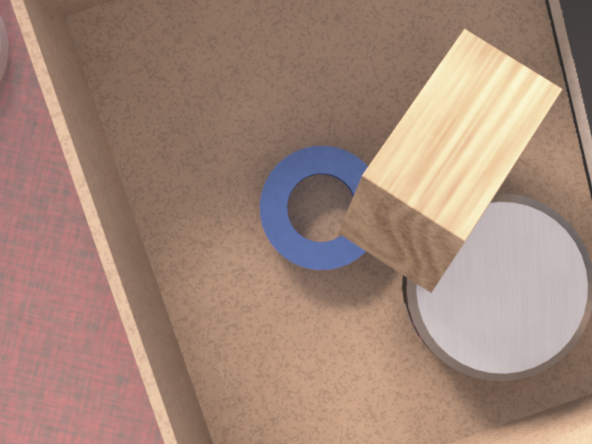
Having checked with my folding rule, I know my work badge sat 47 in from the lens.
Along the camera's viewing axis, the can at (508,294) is 23.8 in out.
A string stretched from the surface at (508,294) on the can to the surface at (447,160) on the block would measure 3.6 in.
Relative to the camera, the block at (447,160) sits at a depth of 21.3 in.
